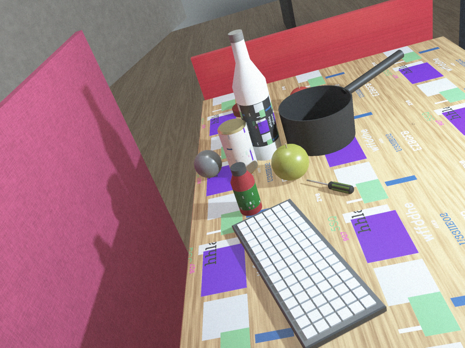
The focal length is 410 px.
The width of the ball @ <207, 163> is 2.5 inches.
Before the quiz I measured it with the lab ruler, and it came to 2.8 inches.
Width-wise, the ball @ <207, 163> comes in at 2.8 inches.
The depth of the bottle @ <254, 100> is 39.1 inches.
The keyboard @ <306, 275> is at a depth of 28.5 inches.
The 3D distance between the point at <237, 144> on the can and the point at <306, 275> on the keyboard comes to 15.5 inches.
